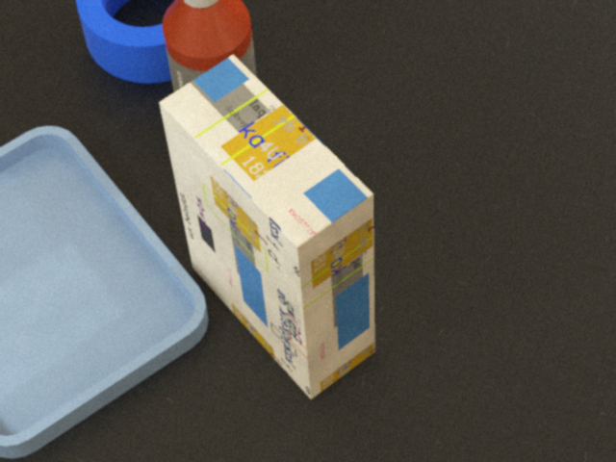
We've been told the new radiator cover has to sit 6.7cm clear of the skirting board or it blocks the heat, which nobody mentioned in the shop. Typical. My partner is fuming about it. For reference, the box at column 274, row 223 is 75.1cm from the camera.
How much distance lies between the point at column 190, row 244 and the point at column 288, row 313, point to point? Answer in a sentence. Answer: It comes to 10.9cm.
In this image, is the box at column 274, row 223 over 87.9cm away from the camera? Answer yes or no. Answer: No.
